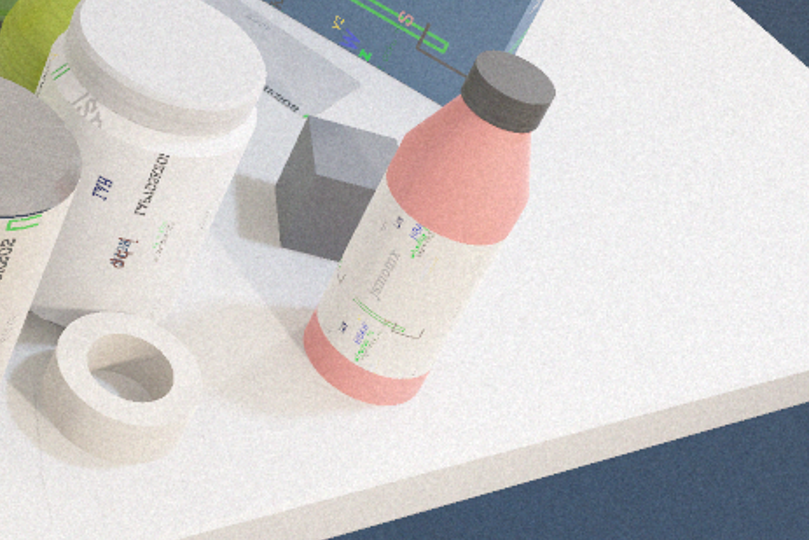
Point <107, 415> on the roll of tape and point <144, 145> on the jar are 3.6 in apart.
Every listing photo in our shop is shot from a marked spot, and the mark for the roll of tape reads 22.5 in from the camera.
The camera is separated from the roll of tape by 22.5 in.
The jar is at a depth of 22.6 in.
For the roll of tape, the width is 2 in.
